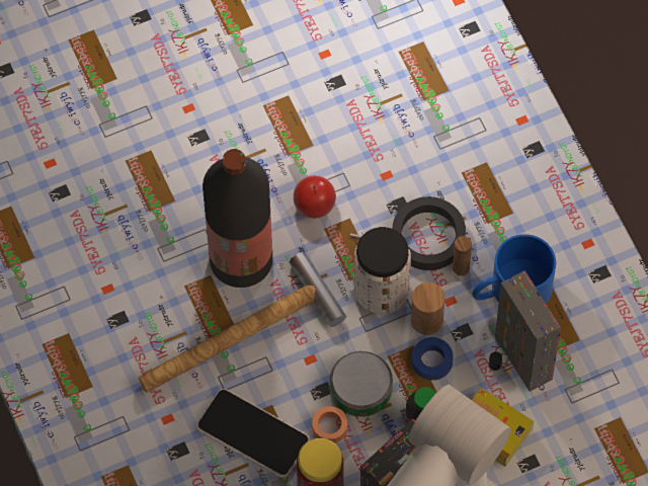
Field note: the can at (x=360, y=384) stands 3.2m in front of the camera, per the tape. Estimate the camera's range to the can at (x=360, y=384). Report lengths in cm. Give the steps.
Depth = 320.0 cm (your figure)
Answer: 320.0 cm
